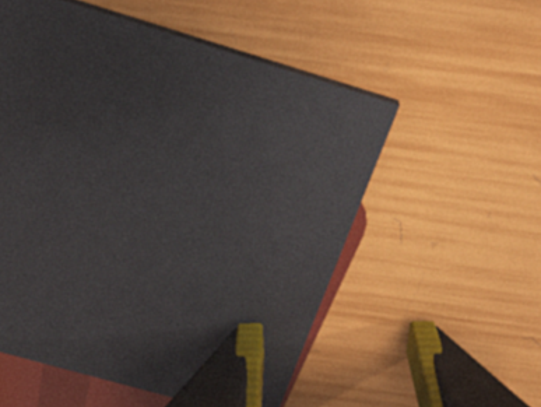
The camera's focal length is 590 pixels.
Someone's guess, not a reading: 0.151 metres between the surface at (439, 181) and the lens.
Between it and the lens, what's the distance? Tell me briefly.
About 0.131 metres.
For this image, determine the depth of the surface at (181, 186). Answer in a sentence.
The surface at (181, 186) sits about 0.135 metres away.
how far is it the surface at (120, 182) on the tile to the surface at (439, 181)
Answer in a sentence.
It comes to 0.073 metres.
